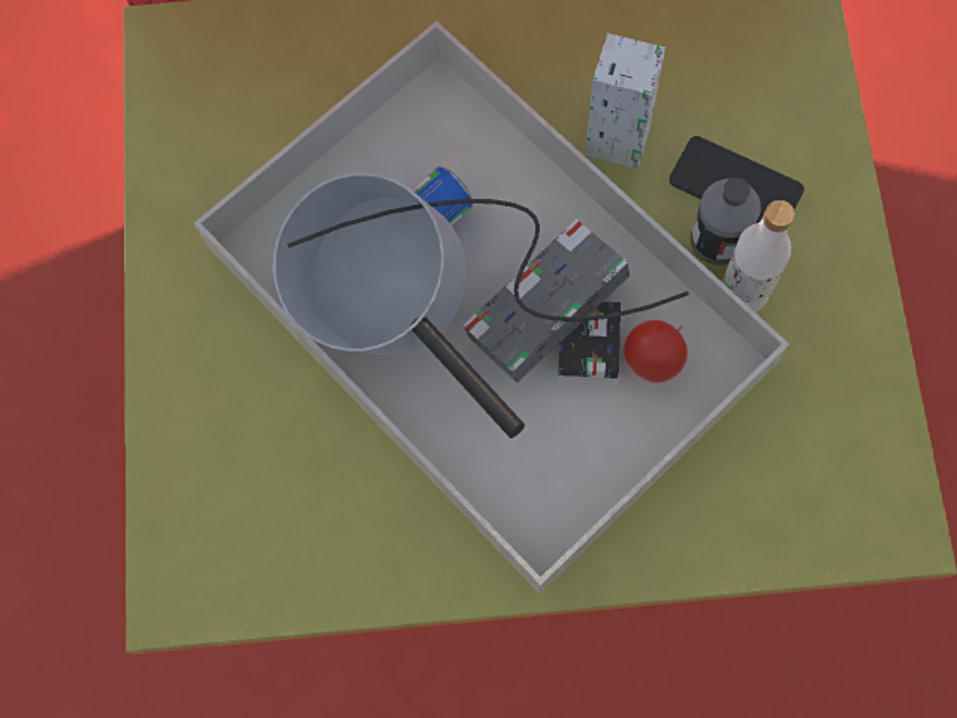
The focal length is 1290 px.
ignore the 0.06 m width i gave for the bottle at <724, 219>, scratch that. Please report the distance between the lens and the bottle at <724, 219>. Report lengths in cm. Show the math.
True size ≈ 5.9 cm
Edge pixels: (700, 204), (742, 233)
Apparent size = √((742 - 700)² + (233 - 204)²) = 51 px
Depth = focal length · true size / apparent size = 1290 · 5.9 / 51 = 149.2 cm
